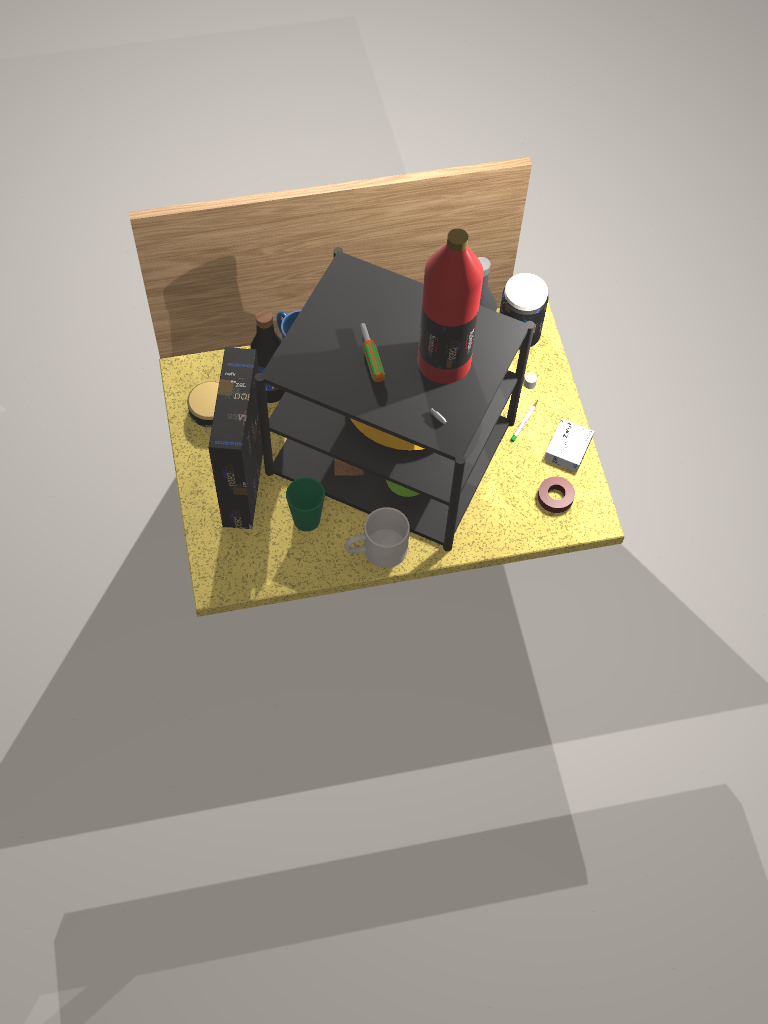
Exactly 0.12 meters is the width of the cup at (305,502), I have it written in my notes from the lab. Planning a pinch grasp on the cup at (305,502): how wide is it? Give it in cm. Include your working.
Real size = 12.0 cm (as stated)
So the width is 12.0 cm.
